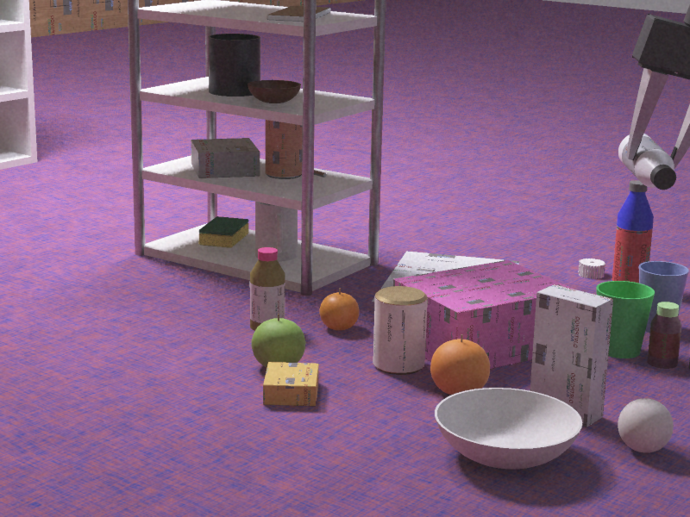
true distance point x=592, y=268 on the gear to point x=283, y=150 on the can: 1.9 feet
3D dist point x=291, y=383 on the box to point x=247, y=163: 2.1 feet
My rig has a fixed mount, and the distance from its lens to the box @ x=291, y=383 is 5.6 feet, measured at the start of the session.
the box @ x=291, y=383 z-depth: 5.6 feet
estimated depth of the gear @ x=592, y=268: 7.4 feet
